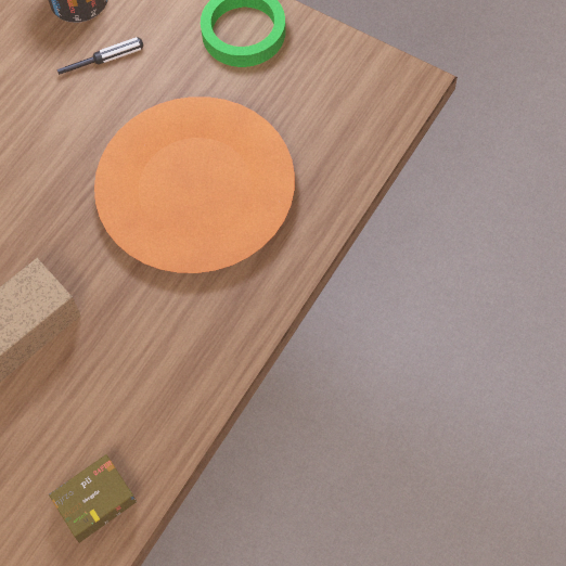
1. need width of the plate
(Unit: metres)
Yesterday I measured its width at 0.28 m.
0.28
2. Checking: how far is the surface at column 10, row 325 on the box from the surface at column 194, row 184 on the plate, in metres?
0.33
